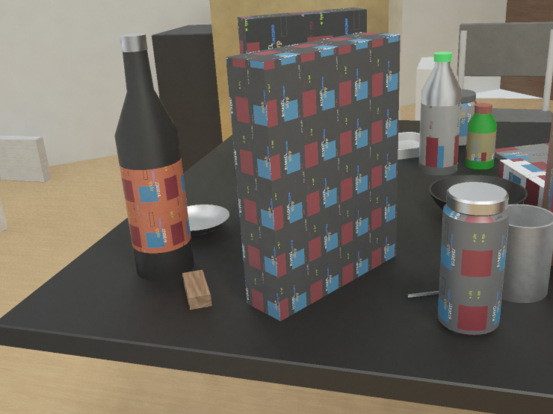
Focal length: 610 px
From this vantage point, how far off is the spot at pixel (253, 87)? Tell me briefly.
Estimated at 58.9 centimeters.
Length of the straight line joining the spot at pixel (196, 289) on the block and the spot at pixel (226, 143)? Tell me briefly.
Straight line: 67.9 centimeters.
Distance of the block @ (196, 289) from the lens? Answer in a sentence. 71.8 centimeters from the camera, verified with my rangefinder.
The depth is 71.8 centimeters.
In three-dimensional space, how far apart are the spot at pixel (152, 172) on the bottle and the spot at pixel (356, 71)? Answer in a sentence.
It comes to 26.5 centimeters.
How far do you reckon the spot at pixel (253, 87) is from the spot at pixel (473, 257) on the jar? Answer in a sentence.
I get 26.9 centimeters.
